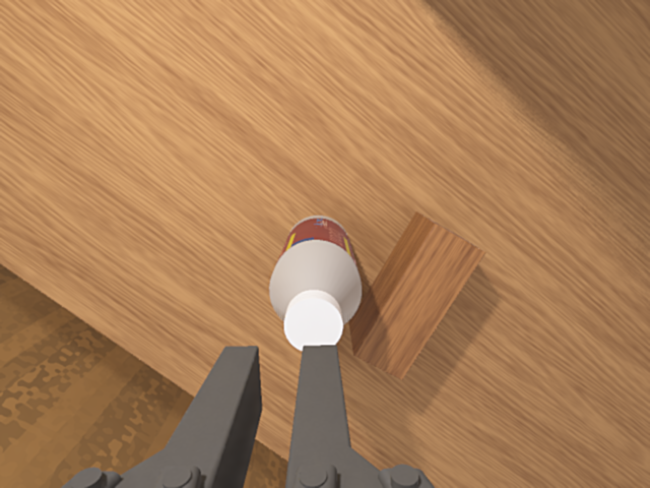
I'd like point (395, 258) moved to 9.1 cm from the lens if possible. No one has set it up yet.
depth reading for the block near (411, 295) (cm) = 33
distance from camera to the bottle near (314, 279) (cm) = 23.8
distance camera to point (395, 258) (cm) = 36.9
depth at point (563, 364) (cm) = 41.8
